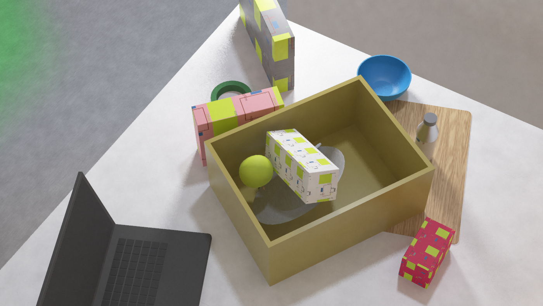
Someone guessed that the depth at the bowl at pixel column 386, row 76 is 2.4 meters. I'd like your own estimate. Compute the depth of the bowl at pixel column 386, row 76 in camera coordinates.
Roughly 2.11 meters.
